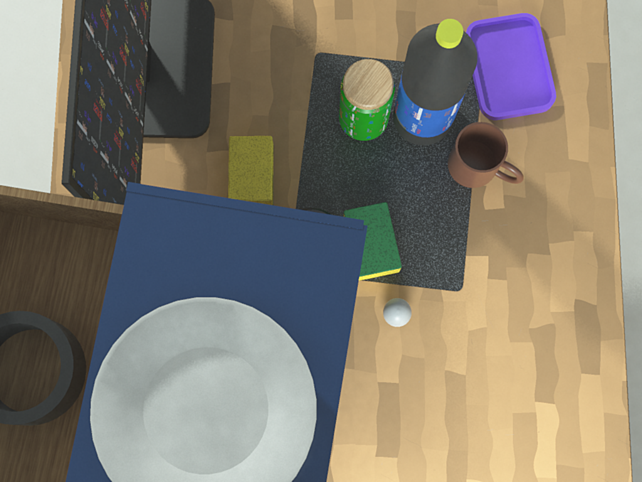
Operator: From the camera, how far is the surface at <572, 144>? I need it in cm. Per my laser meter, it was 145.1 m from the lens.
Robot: About 145.1 centimetres, going by the photo. Is 145.1 m a typo?
